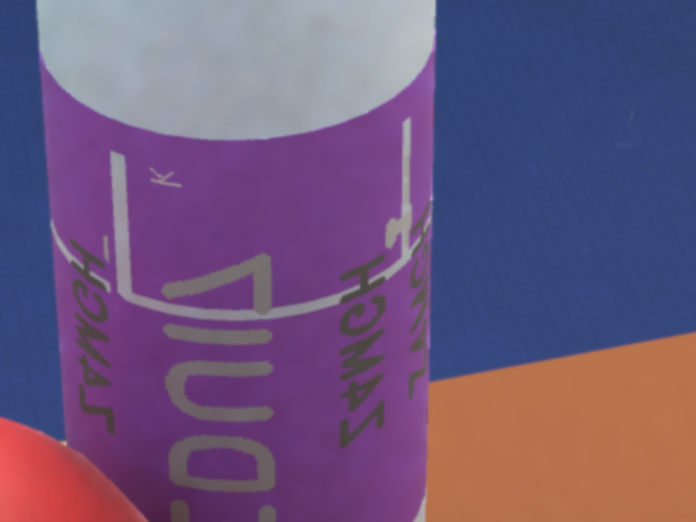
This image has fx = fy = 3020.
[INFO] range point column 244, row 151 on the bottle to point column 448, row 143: 1.56m
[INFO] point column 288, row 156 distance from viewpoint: 0.43m
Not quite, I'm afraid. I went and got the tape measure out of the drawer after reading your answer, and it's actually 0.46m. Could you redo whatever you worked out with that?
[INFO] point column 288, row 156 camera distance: 0.46m
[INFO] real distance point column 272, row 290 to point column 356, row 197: 0.02m
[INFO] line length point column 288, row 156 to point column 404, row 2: 0.03m
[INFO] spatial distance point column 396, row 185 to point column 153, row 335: 0.05m
